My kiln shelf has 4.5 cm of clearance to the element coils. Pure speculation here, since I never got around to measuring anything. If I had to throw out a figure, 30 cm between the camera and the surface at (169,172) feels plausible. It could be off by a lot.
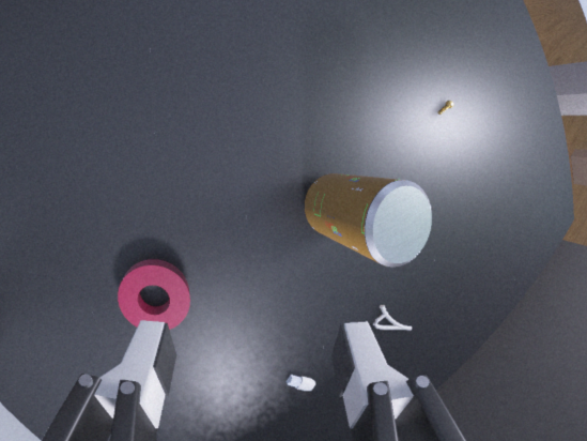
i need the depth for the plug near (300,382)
Maybe 35.6 cm.
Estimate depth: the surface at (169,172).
Looks like 27.2 cm.
